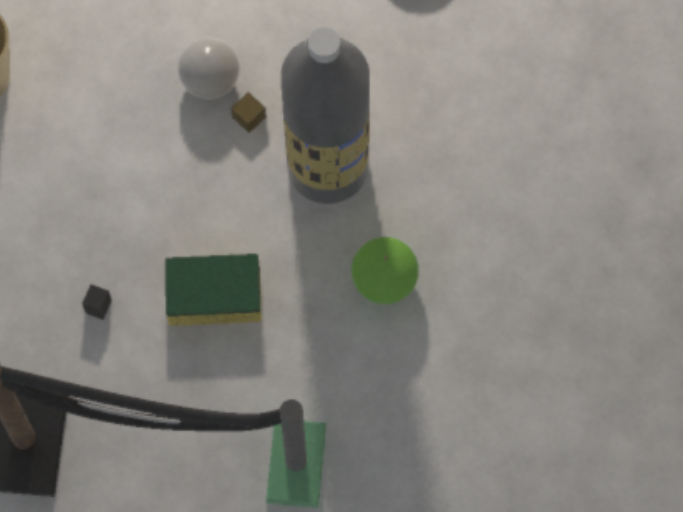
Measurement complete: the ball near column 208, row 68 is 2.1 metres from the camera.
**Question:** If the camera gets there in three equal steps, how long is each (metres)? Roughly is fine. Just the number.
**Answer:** 0.7

